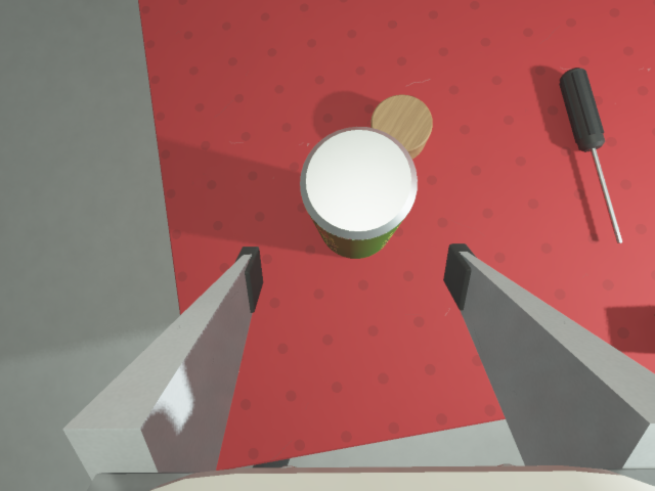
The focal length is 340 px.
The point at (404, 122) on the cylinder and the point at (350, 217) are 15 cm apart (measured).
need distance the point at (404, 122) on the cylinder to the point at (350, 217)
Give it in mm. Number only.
150

